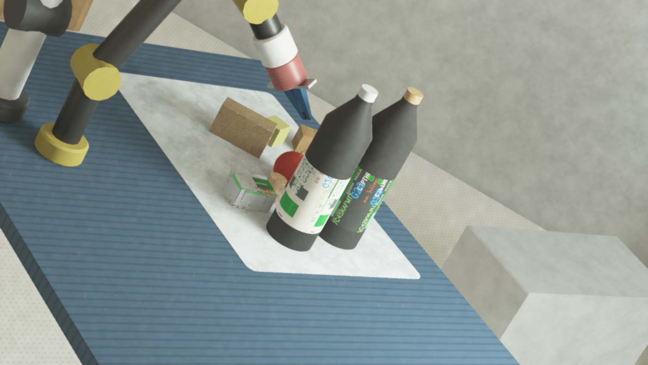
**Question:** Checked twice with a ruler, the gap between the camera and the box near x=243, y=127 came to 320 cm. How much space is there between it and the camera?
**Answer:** 320 cm.

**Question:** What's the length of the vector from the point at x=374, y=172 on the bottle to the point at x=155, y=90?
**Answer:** Around 50 cm.

